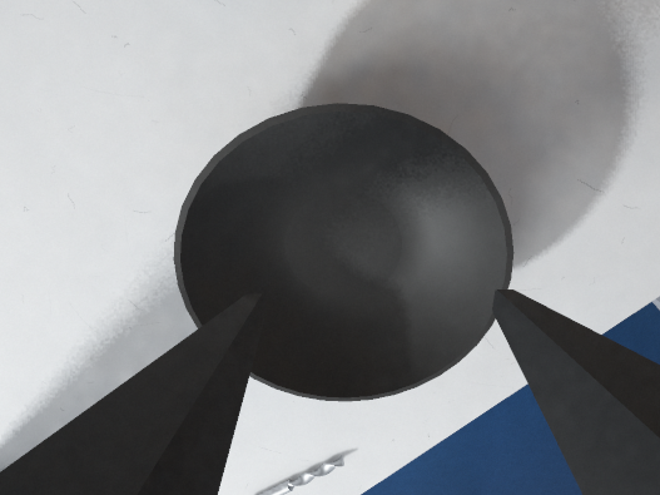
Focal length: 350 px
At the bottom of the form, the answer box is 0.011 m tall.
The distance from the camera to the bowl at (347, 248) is 0.2 m.
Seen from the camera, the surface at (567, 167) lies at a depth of 0.179 m.
